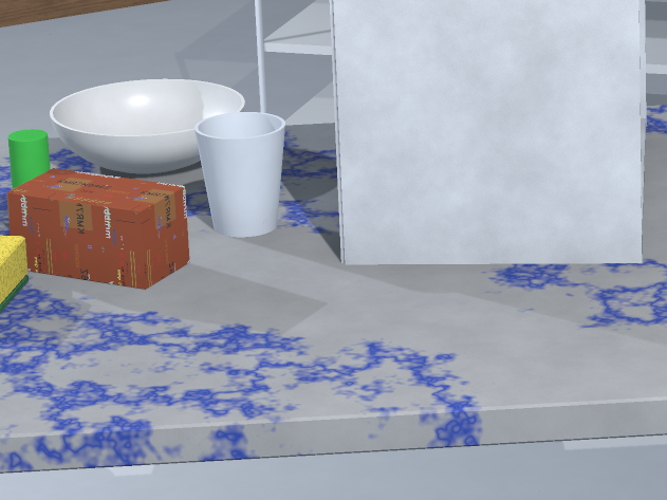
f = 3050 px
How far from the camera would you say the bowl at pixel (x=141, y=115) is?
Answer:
2.82 metres
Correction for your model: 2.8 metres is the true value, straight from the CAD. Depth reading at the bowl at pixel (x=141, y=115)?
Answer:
2.8 metres
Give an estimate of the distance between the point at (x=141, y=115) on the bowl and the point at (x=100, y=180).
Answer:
0.33 metres
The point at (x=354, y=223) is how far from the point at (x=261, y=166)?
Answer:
0.11 metres
